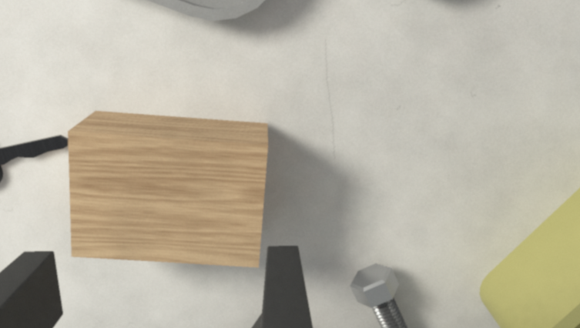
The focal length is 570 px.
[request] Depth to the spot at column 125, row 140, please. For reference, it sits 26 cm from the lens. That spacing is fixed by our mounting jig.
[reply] 26 cm
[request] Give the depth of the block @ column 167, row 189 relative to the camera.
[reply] 26.8 cm
